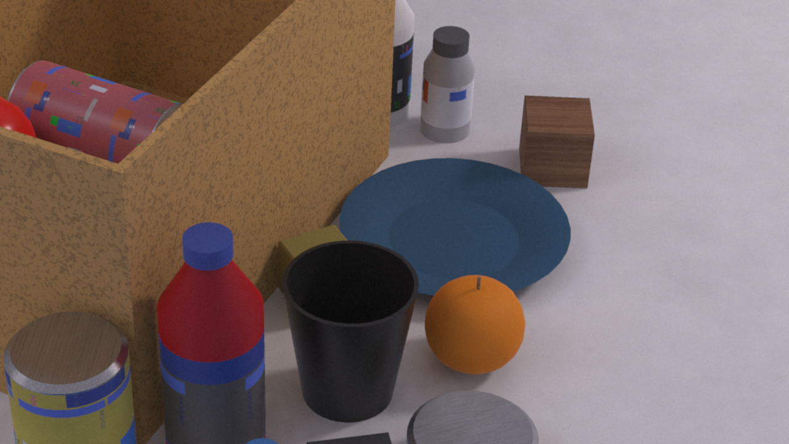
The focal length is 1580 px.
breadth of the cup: 0.079 m
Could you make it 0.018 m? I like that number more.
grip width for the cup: 0.079 m
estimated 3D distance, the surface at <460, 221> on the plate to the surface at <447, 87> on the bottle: 0.126 m
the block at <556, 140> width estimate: 0.059 m
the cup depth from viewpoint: 1.011 m
